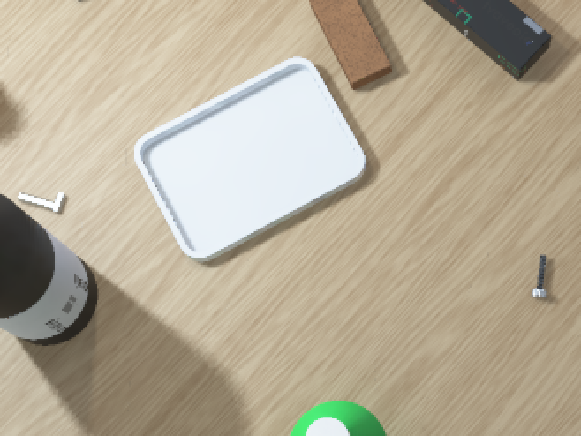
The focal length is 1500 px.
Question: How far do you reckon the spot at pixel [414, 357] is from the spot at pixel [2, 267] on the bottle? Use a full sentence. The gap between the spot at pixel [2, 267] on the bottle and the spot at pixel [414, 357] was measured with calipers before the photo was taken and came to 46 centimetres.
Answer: A straight line from the spot at pixel [2, 267] on the bottle to the spot at pixel [414, 357] would be 46 centimetres long.

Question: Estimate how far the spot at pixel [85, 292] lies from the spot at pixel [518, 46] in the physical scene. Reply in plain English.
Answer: Straight-line distance, the spot at pixel [518, 46] to the spot at pixel [85, 292]: 52.2 centimetres.

